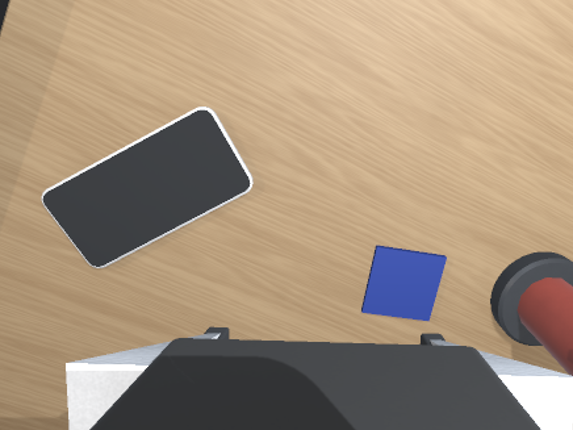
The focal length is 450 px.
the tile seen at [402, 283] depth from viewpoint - 400 millimeters
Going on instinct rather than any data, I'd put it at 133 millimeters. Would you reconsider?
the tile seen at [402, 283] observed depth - 400 millimeters
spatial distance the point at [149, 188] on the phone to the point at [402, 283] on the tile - 230 millimeters
